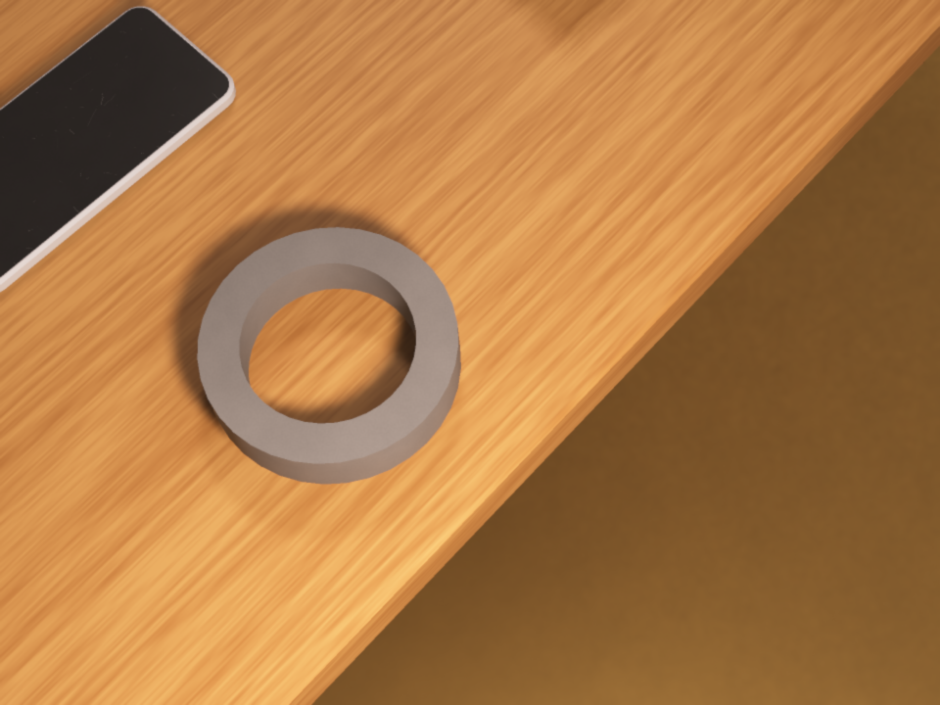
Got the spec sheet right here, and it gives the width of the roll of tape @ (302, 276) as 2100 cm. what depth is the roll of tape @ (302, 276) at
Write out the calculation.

2100 cm can't be right, so I'll go by the picture.
True size ≈ 11.0 cm
Opposite edges: (211, 403), (452, 306)
Size in the image = √((452 − 211)² + (403 − 306)²) = 260 px
Focal length ≈ 1580 px
Depth = focal length × true size ÷ size in the image = 1580 × 11.0 ÷ 260 = 66.8 cm
